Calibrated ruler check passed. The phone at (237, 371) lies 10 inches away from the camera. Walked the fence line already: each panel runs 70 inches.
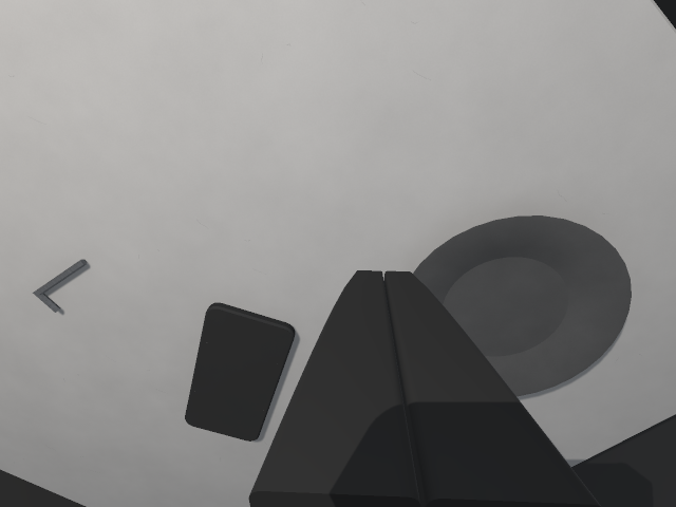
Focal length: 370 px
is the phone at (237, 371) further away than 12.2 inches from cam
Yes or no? no
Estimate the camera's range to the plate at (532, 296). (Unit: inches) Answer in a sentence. Measured from the camera, the plate at (532, 296) is 8.5 inches away.
